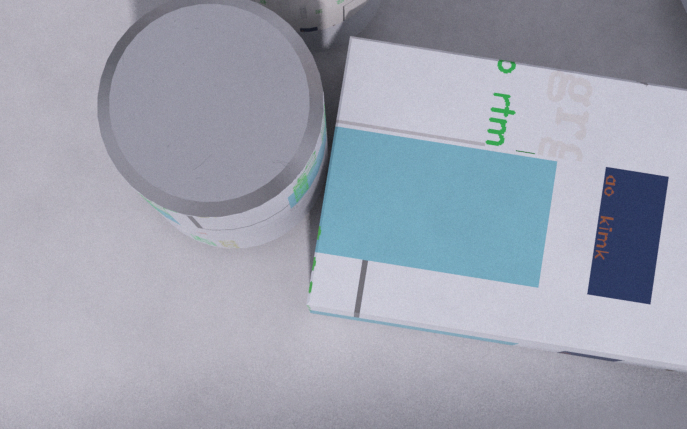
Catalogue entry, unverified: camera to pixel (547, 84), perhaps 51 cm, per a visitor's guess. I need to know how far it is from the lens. 57.1 cm.
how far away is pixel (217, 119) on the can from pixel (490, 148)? 10.2 cm.
